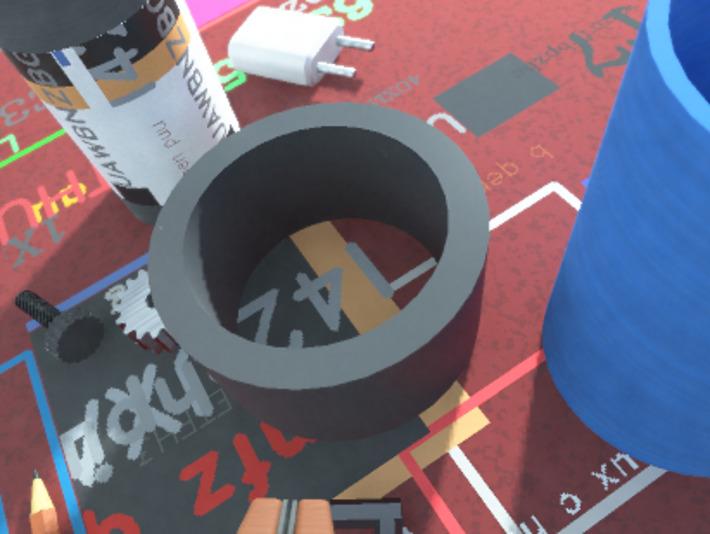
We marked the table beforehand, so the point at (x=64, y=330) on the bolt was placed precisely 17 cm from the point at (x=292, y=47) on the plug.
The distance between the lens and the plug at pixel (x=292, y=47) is 27.1 cm.
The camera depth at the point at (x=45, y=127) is 30 cm.
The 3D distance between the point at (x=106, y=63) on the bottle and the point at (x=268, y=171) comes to 6.3 cm.
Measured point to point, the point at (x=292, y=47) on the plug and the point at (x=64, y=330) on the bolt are 17 cm apart.
